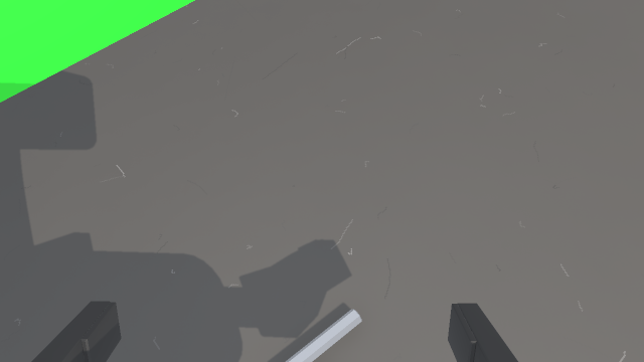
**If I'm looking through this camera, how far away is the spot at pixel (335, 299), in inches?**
7.8

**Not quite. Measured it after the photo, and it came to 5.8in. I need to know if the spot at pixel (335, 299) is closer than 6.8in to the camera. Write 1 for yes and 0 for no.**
1

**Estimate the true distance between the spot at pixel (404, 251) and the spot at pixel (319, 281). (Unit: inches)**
1.2

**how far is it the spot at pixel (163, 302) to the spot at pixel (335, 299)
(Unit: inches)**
2.3

